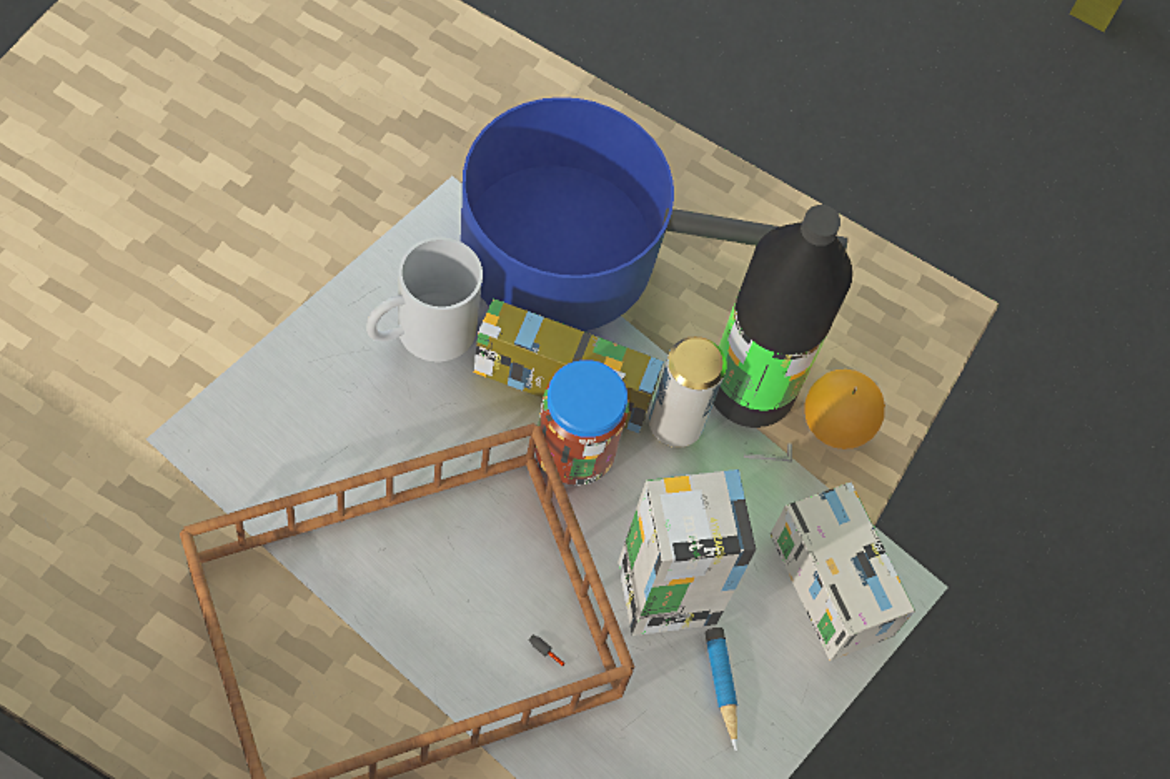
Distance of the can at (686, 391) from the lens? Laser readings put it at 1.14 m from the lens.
1.14 m
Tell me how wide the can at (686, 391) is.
About 0.04 m
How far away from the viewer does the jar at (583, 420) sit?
About 1.12 m
